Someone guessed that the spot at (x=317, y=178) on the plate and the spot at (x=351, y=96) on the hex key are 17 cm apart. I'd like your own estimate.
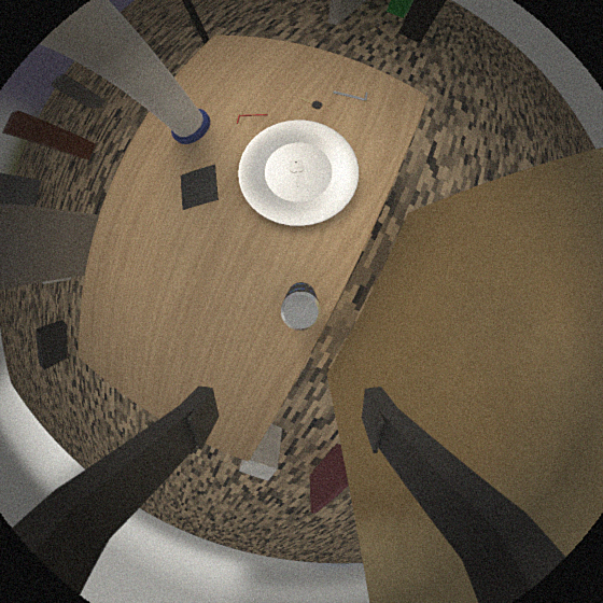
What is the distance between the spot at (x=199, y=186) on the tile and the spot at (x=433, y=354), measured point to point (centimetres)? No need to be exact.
70 cm

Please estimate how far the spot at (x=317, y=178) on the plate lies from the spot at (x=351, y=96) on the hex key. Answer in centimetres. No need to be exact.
23 cm

